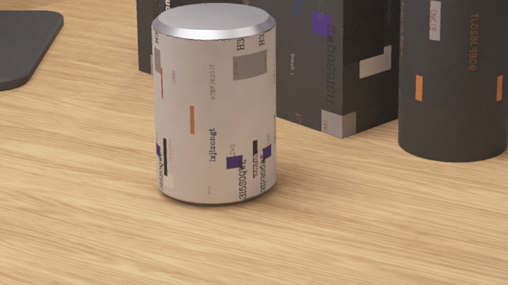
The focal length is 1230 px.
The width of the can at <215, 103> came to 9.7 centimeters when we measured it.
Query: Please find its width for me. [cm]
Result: In reality, the can at <215, 103> is 9.7 centimeters wide.
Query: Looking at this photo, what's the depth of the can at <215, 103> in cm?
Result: The depth of the can at <215, 103> is 96.3 centimeters.
